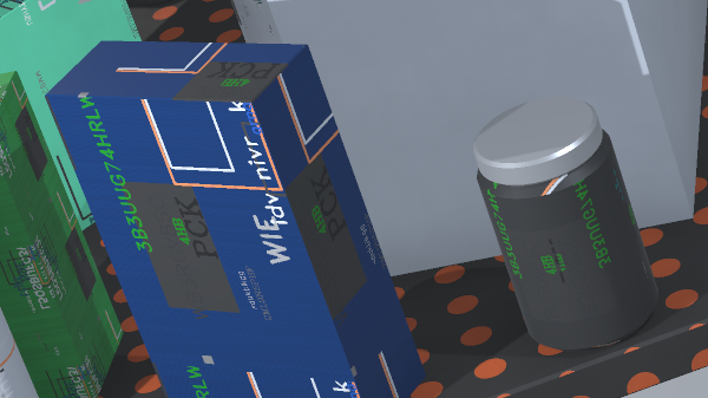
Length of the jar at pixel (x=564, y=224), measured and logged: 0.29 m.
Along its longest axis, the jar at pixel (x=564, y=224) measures 0.29 m.
